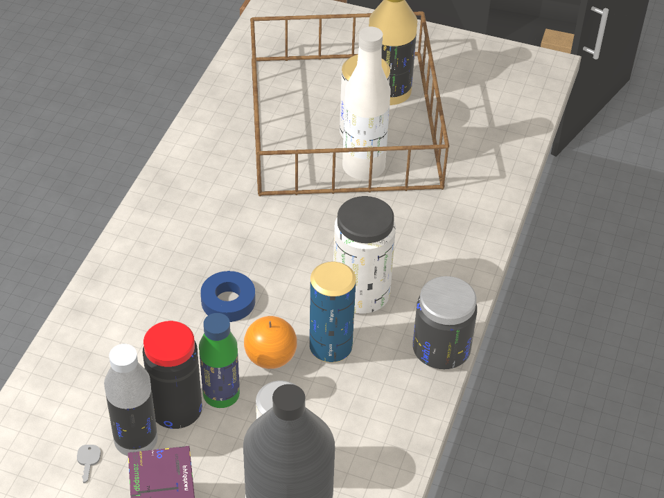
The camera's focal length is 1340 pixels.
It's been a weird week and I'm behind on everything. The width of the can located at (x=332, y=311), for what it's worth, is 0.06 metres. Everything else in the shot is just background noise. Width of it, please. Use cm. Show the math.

True size = 6.0 cm (given)
No estimate is needed, so the answer is 6.0 cm.
